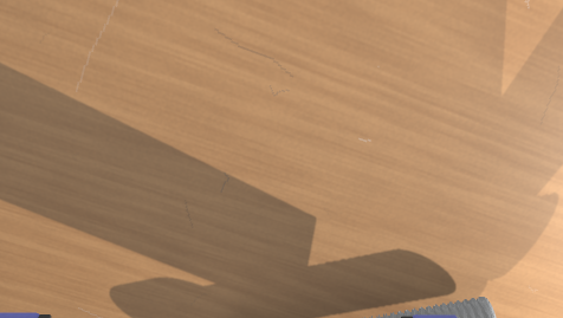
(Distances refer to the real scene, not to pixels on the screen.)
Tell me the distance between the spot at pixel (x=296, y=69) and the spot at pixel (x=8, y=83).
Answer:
54 millimeters
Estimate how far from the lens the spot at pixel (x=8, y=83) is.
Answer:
103 millimeters
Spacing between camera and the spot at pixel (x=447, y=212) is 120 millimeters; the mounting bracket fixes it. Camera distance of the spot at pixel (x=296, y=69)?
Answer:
104 millimeters
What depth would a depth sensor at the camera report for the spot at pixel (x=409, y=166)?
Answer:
115 millimeters
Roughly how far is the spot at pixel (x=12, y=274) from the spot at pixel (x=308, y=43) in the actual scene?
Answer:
80 millimeters
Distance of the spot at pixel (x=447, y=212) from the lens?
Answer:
120 millimeters
